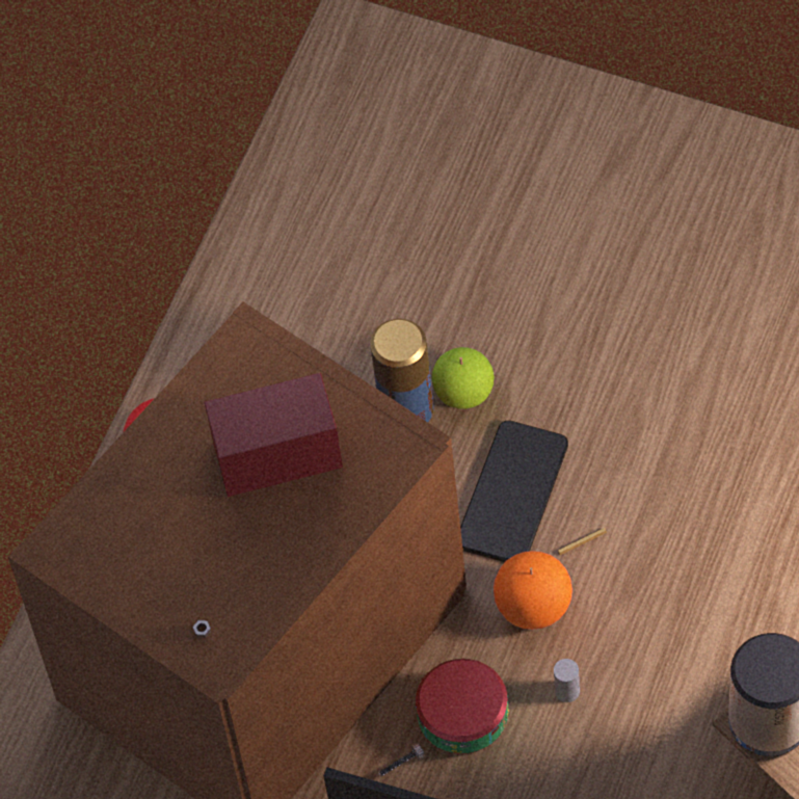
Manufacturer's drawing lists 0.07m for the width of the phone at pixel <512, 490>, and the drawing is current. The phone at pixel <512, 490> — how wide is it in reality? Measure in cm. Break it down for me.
True span ~ 7.0 cm (as stated)
No estimate is needed, so the answer is 7.0 cm.
